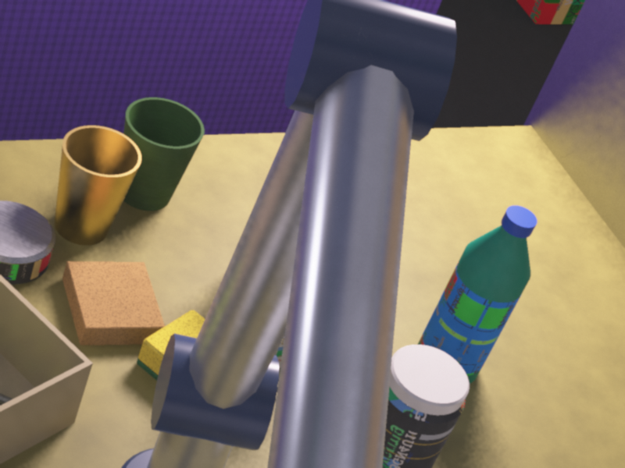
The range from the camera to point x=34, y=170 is 1.5 meters.
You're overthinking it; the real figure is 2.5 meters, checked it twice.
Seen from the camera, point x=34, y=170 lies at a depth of 2.5 meters.
